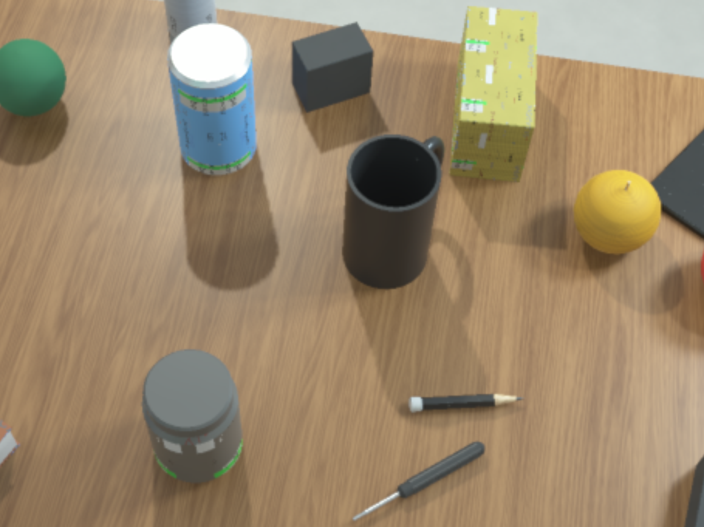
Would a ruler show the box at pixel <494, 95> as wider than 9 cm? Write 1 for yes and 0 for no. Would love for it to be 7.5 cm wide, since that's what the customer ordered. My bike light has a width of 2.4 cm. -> 0
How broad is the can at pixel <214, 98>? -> 6.3 cm
